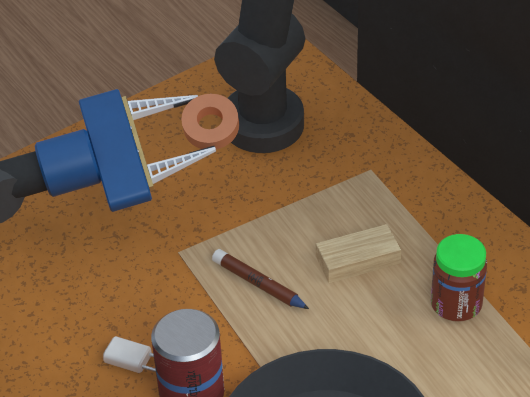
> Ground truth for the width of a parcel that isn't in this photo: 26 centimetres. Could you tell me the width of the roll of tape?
7 centimetres.
